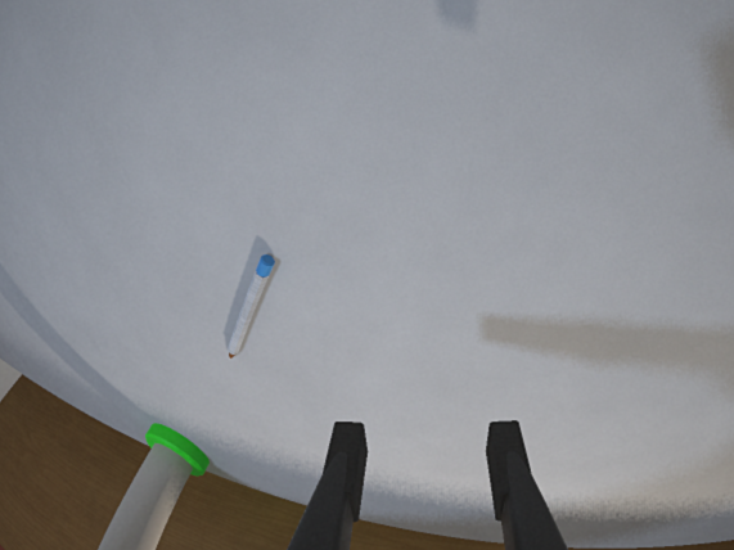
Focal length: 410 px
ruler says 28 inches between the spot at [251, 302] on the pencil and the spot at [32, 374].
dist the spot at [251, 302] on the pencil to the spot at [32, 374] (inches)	28
